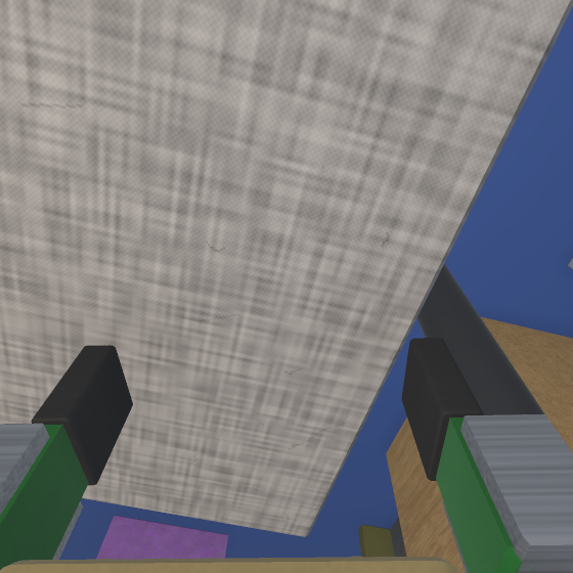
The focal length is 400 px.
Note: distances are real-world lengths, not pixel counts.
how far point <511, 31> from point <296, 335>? Around 0.089 m
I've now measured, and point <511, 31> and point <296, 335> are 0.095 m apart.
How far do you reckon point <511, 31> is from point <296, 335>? 0.095 m
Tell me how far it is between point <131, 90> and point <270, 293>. Around 0.064 m
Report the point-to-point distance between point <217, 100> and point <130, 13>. Around 0.025 m
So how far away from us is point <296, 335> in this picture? Around 0.13 m
